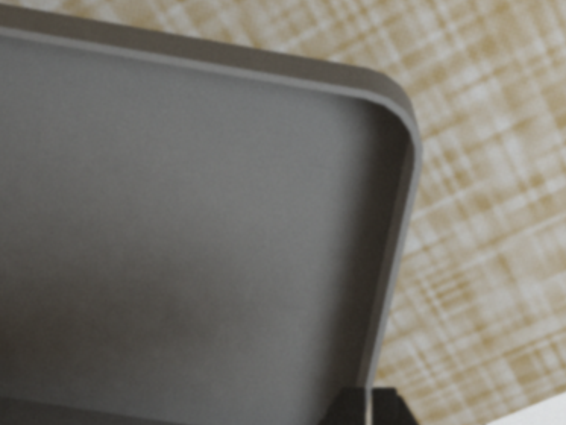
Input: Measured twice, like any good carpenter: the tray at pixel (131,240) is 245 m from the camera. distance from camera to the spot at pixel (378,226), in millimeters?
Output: 232 millimeters
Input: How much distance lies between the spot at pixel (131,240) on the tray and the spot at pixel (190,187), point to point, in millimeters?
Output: 31 millimeters
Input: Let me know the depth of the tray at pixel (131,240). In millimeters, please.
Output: 245 m can't be right. It looks like about 245 millimeters.
